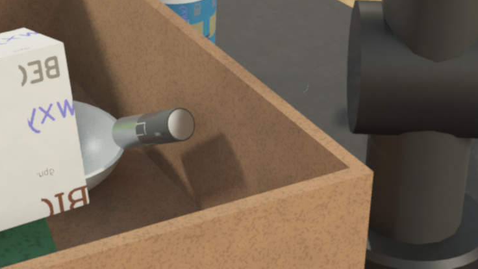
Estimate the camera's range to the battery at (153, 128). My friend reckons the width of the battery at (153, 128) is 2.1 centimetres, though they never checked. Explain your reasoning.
Physical span ≈ 2.0 cm
Endpoints: (151, 112), (155, 144)
Apparent span = √((155 − 151)² + (144 − 112)²) = 32 px
Focal length ≈ 1350 px
Distance = focal length × physical span / apparent span = 1350 × 2.0 / 32 = 84.4 cm
